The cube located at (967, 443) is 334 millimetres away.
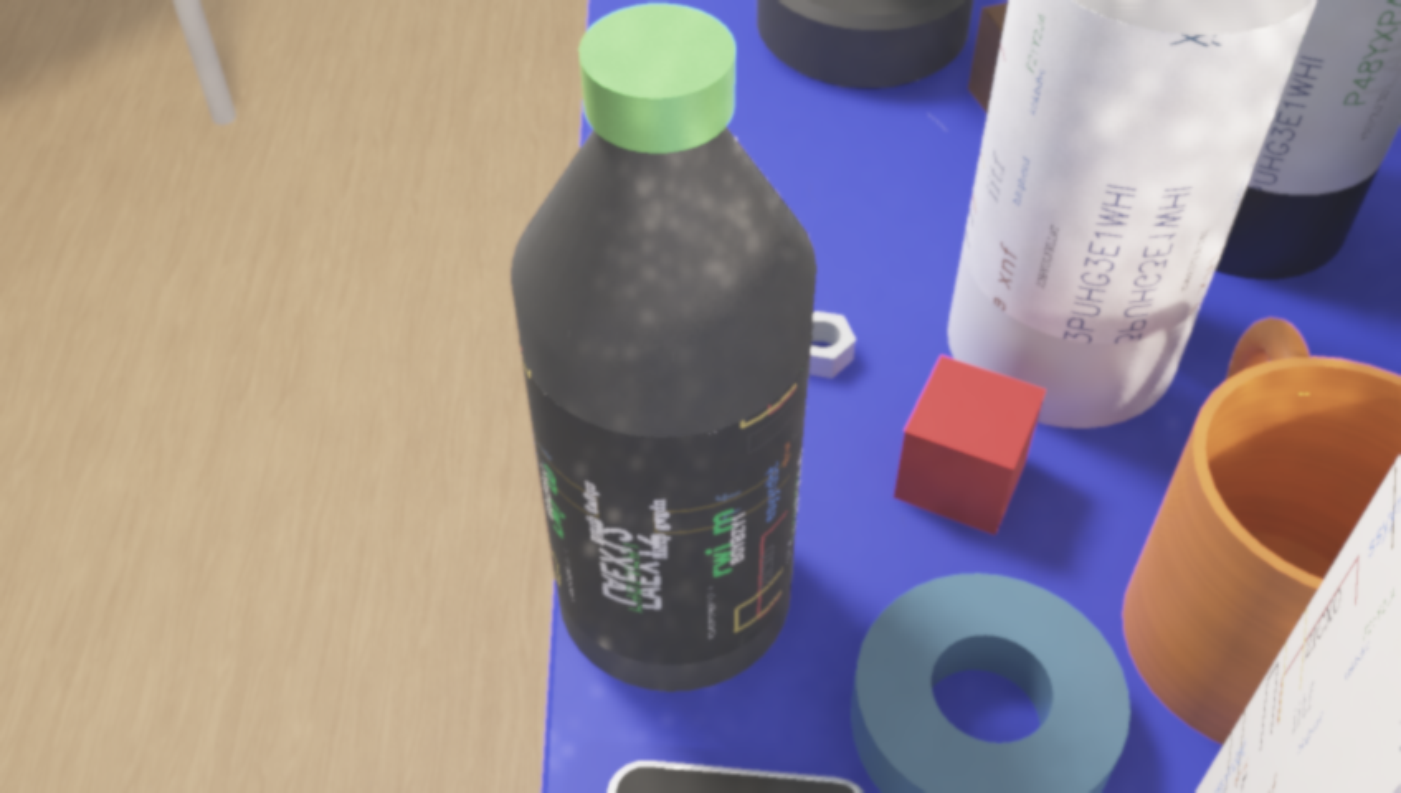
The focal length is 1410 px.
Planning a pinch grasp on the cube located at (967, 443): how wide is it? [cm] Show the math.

Depth ≈ 33.4 cm (your figure)
Opposite edges: (909, 422), (1024, 463)
Span in the image = sqrt((1024 - 909)^2 + (463 - 422)^2) = 122 px
True span = depth * span in the image / focal length = 33.4 * 122 / 1410 = 2.9 cm
